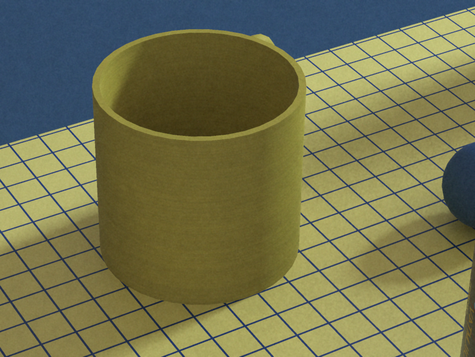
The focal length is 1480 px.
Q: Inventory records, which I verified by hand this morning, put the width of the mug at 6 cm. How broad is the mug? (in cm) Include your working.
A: Physical span = 6.0 cm (as stated)
So the width is 6.0 cm.
